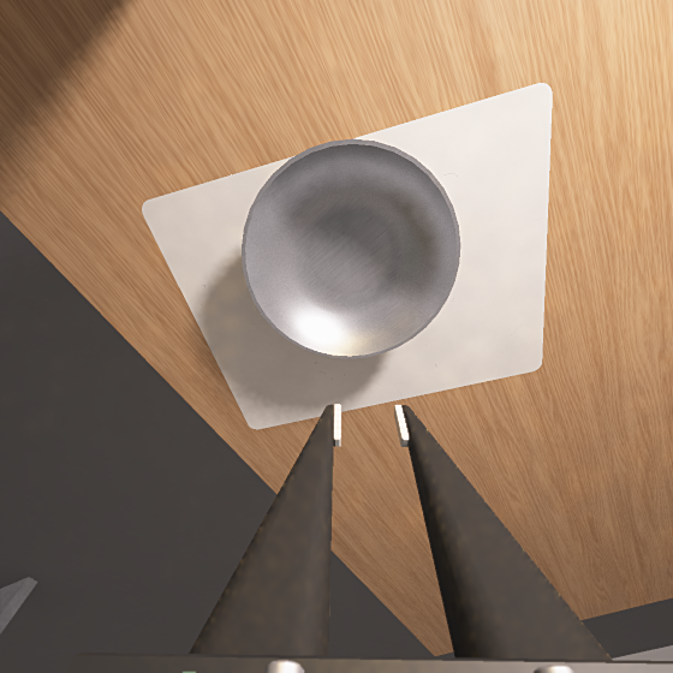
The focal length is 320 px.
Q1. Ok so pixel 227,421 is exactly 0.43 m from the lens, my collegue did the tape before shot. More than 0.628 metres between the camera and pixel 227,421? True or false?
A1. false

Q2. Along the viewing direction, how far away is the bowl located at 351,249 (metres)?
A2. Depth: 0.325 metres.

